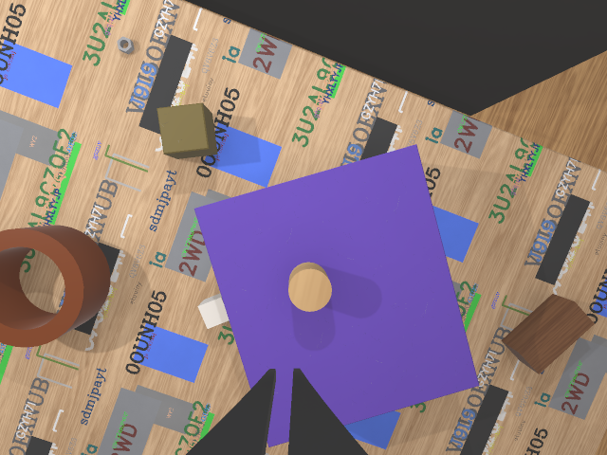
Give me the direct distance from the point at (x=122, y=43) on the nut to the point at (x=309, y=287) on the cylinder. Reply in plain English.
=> It's about 305 millimeters.
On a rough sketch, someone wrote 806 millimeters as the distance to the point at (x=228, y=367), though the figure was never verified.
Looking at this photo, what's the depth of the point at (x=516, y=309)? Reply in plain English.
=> The camera is 390 millimeters from the point at (x=516, y=309).
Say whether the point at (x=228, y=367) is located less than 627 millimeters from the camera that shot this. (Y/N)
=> Y
